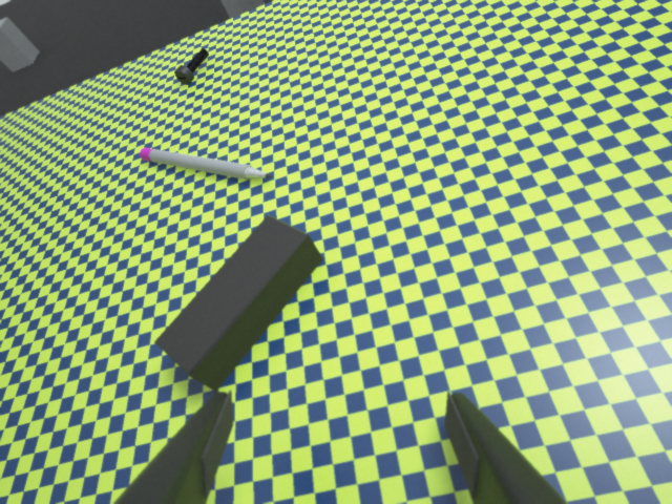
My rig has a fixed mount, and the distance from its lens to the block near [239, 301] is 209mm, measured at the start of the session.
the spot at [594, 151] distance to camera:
223mm
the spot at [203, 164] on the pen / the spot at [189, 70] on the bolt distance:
140mm
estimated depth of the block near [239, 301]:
209mm
